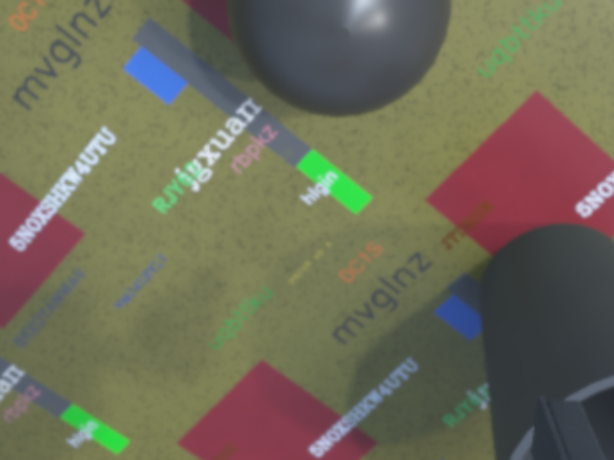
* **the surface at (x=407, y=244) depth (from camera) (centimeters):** 32.7
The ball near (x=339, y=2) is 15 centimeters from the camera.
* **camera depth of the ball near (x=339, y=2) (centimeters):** 15
